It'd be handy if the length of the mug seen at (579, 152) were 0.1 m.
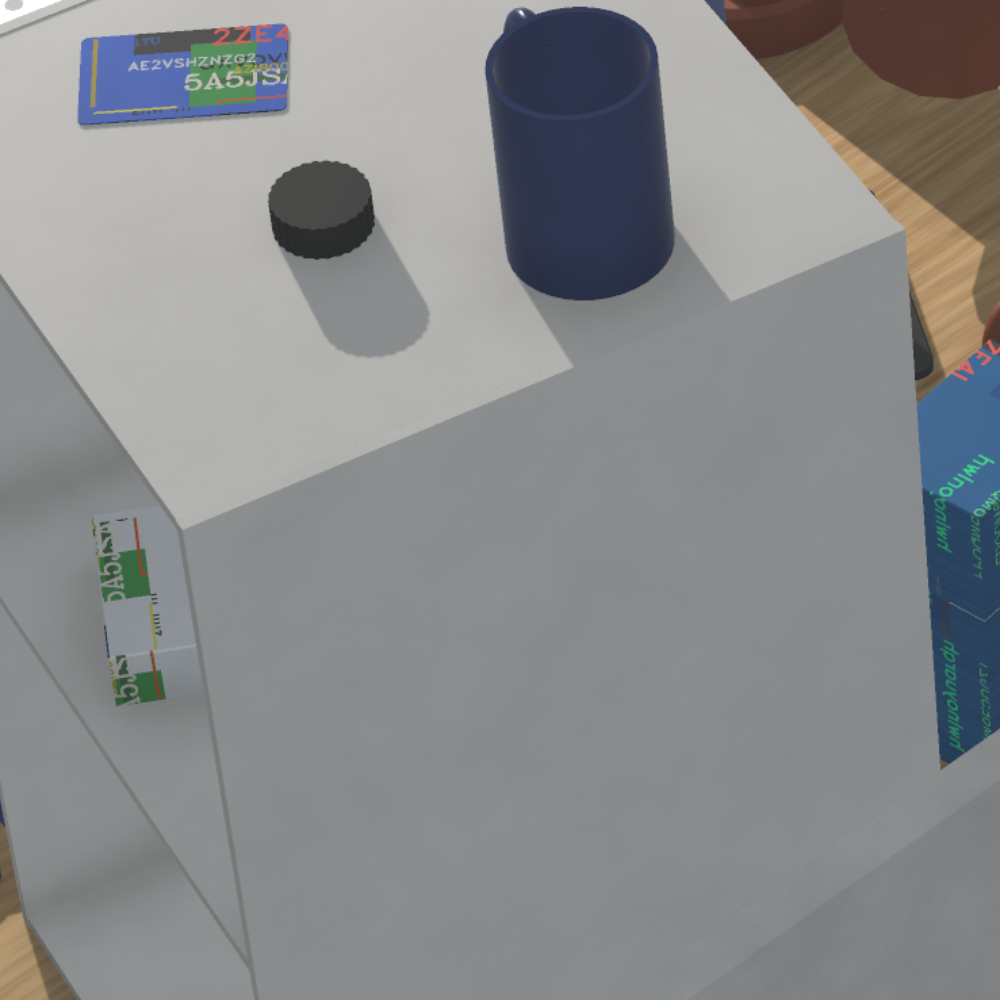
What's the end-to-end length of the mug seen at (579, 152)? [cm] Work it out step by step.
Distance from the camera ≈ 287.6 cm
Edges: (566, 8), (594, 299)
Apparent span = √((594 - 566)² + (299 - 8)²) = 292 px
Focal length ≈ 7330 px
Physical span = distance from the camera · apparent span / focal length = 287.6 · 292 / 7330 = 11.5 cm
